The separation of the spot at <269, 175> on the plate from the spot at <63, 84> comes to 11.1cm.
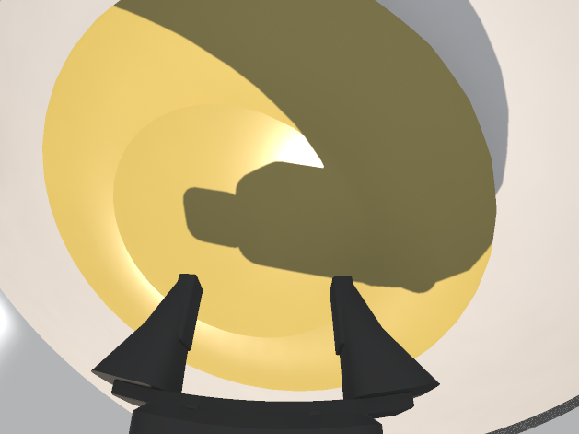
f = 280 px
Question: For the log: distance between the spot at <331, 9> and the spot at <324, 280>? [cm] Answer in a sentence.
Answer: From the spot at <331, 9> to the spot at <324, 280> it is 11.4 cm.

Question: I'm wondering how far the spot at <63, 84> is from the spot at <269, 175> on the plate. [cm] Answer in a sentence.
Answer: The segment joining the spot at <269, 175> on the plate and the spot at <63, 84> has a length of 11.1 cm.

